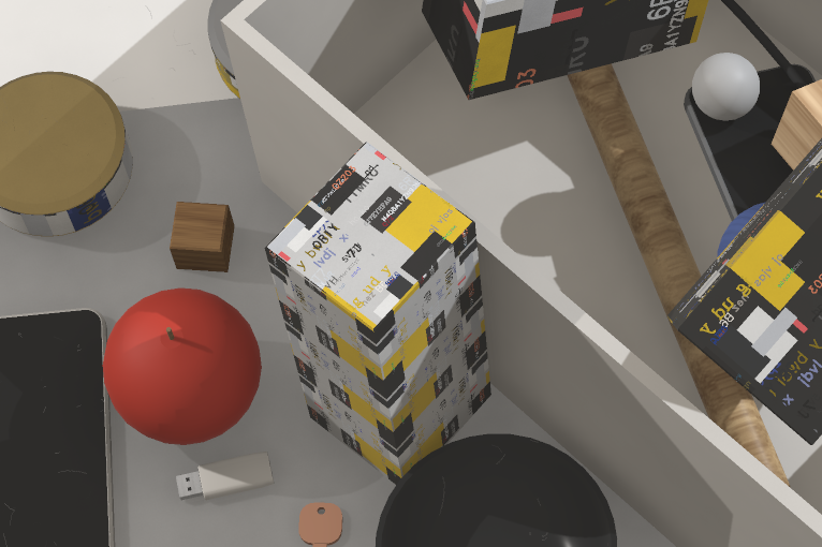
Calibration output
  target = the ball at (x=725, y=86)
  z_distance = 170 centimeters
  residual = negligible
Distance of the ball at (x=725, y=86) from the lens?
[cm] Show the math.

Distance: about 170.0 cm (your figure)
No estimate is needed, so the answer is 170.0 cm.
